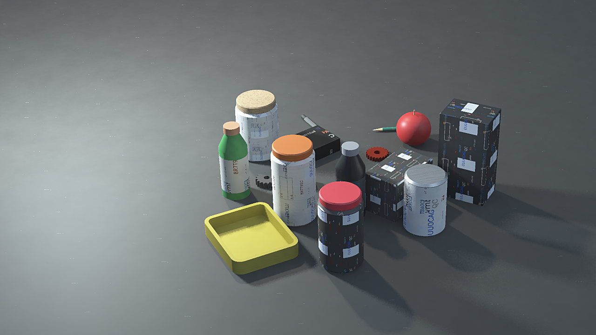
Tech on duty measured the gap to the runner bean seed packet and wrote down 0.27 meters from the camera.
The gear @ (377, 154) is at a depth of 2.04 meters.
